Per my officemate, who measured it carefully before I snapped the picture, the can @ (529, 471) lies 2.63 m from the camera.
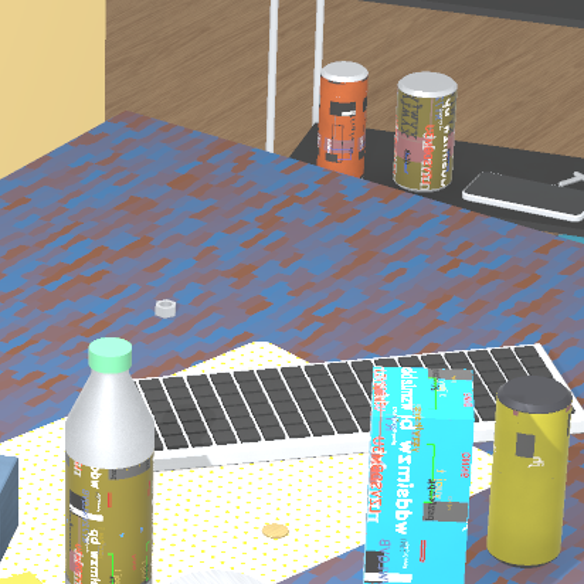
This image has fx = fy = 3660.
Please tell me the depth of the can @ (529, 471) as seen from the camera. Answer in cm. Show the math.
Distance from the camera = 263.0 cm (given)
Answer: 263.0 cm
